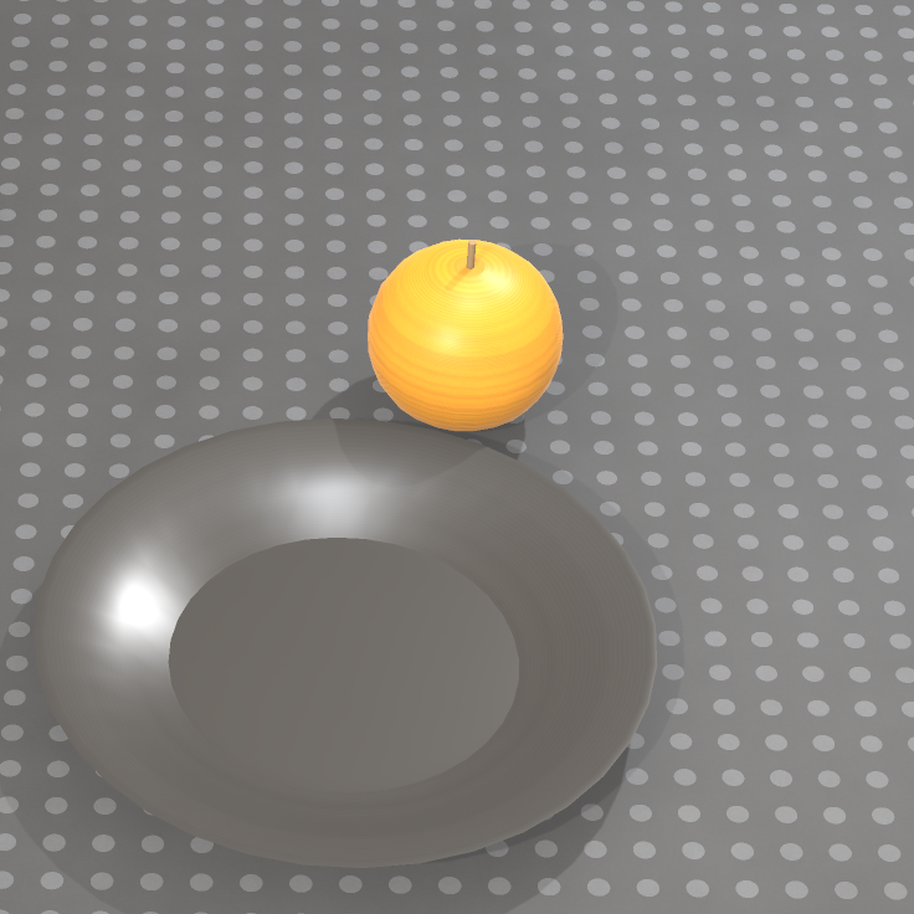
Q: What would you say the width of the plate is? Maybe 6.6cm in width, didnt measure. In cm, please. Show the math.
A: Depth ~ 107.0 cm
Opposite edges: (35, 643), (656, 643)
Size in the image = 656 - 35 = 621 px
Focal length ~ 3580 px
True size = depth * size in the image / focal length = 107.0 * 621 / 3580 = 18.6 cm
